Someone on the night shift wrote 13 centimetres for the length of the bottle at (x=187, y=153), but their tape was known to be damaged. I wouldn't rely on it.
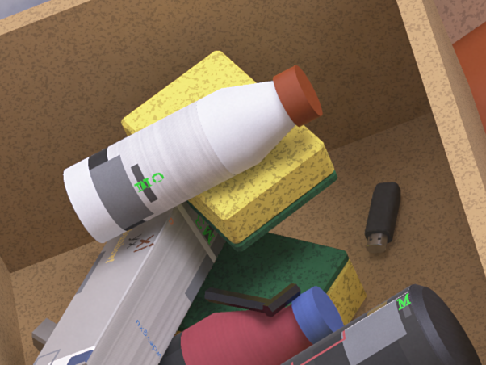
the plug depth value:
194 centimetres
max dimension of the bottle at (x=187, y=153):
14 centimetres
